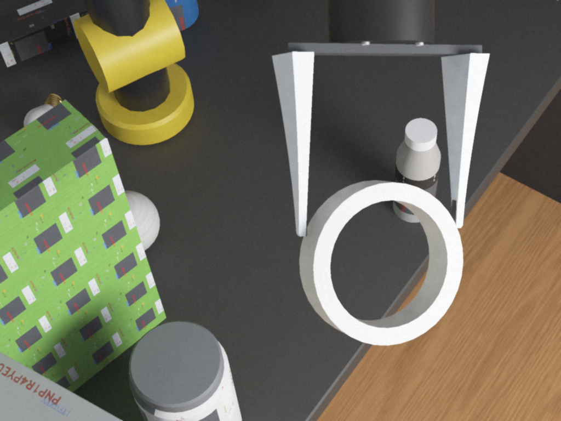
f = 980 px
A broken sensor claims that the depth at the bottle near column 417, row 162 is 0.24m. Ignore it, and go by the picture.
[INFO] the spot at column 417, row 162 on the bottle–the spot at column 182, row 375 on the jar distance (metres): 0.32
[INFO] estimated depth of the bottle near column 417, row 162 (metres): 0.95
